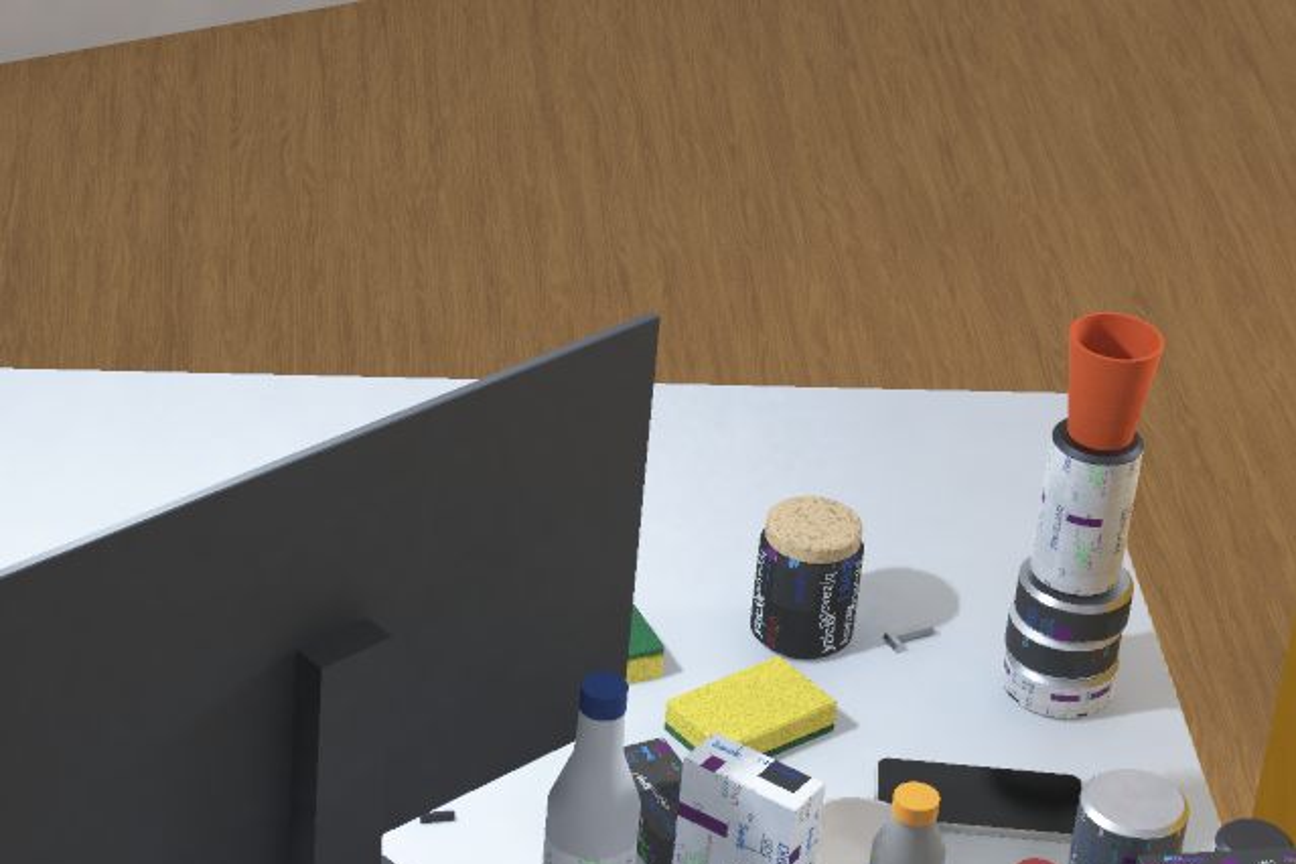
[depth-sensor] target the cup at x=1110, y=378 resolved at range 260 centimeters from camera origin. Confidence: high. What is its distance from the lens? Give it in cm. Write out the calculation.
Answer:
Depth ≈ 260.0 cm (as stated)
So the depth is 260.0 cm.
